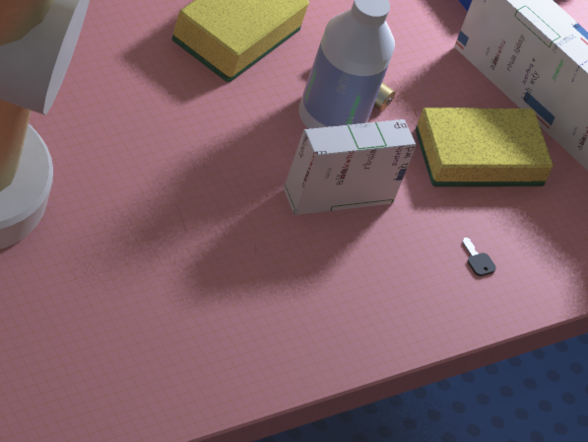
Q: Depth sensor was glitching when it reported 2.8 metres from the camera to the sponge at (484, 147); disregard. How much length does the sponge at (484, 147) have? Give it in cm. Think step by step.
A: Distance from the camera ≈ 218.7 cm
Edge pixels: (421, 147), (546, 146)
Span in pixels = √((546 - 421)² + (147 - 146)²) = 125 px
Focal length ≈ 2580 px
Physical span = distance from the camera × span in pixels / focal length = 218.7 × 125 / 2580 = 10.6 cm
